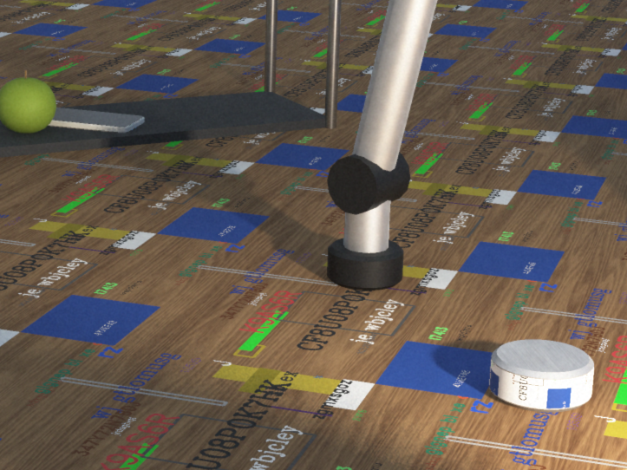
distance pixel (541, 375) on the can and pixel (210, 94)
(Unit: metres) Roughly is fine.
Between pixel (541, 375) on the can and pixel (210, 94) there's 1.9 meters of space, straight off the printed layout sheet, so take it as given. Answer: 1.9 meters
